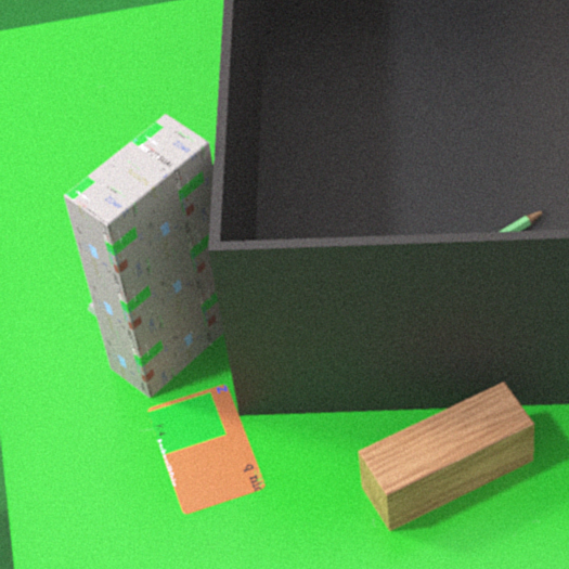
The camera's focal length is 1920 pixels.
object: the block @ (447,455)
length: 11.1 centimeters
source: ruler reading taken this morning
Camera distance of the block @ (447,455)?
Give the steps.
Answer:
Actual size ≈ 11.1 cm (given)
Edge pixels: (366, 494), (527, 417)
Apparent size = √((527 - 366)² + (494 - 417)²) = 178 px
Distance = focal length × actual size / apparent size = 1920 × 11.1 / 178 = 119.7 cm
